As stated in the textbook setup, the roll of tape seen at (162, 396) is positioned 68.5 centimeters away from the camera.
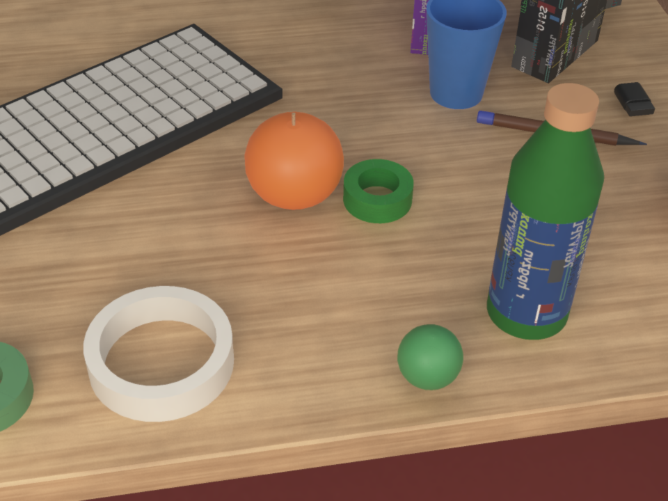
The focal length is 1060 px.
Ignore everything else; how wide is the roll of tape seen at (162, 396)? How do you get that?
Depth = 68.5 cm (from the question)
Edge pixels: (88, 370), (231, 337)
Apparent span = sqrt((231 - 88)**2 + (370 - 337)**2) = 147 px
Actual span = depth * apparent span / focal length = 68.5 * 147 / 1060 = 9.5 cm
